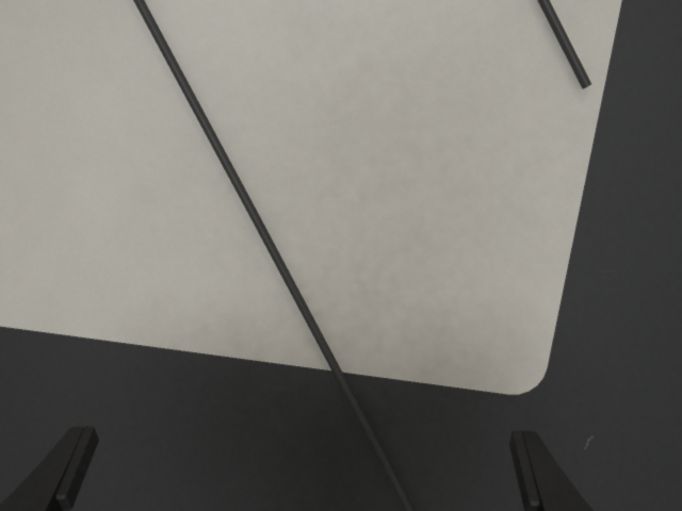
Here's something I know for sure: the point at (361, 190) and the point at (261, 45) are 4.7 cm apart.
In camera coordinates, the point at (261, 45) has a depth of 16.6 cm.
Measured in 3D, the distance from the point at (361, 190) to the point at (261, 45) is 4.7 cm.
